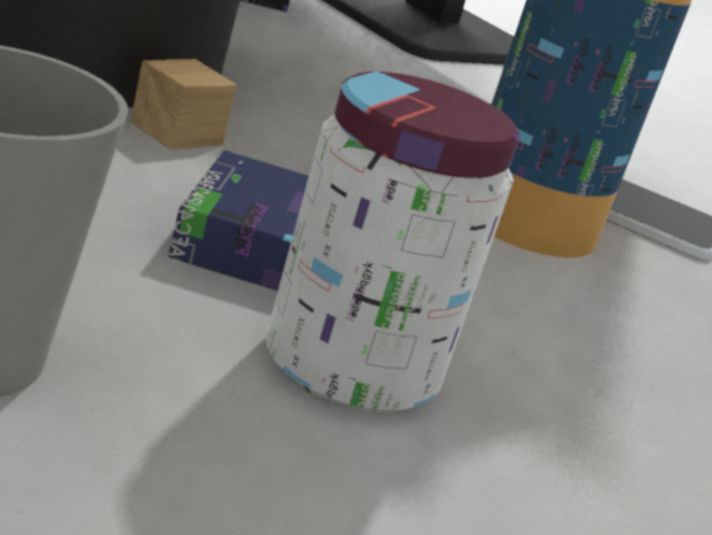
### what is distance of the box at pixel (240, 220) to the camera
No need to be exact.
21 inches

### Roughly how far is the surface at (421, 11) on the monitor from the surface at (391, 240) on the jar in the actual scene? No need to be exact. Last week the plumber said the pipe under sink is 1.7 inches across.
28 inches

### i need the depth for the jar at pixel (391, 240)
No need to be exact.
17 inches

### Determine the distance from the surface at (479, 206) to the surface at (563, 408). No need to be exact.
5 inches

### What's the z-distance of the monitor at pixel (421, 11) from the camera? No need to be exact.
44 inches

